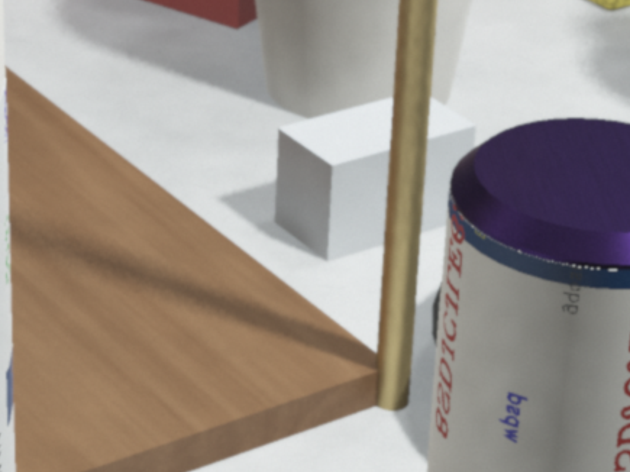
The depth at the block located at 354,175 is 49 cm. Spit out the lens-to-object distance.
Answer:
49 cm
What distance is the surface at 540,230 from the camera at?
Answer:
29.8 cm
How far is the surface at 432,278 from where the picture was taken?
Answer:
49.2 cm
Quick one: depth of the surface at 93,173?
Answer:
51.1 cm
